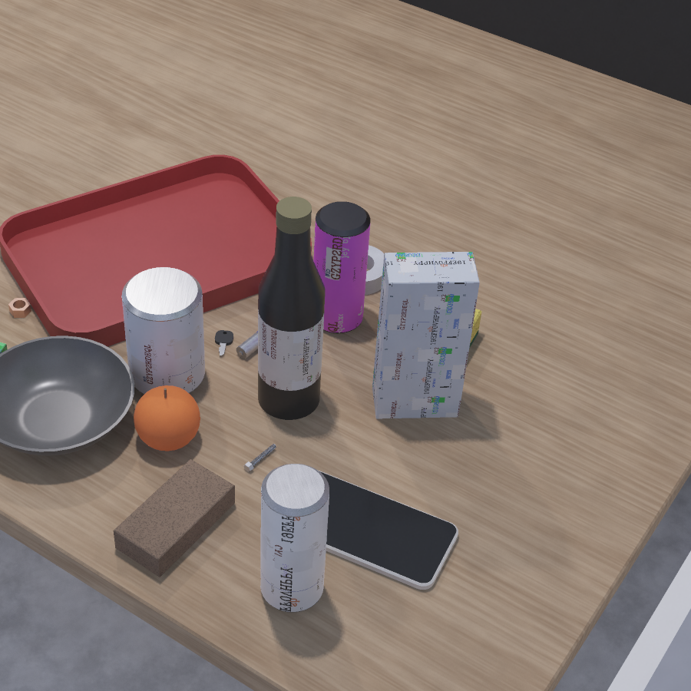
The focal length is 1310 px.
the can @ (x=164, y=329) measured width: 3 inches
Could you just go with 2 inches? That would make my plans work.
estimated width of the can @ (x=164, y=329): 3 inches
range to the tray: 57 inches
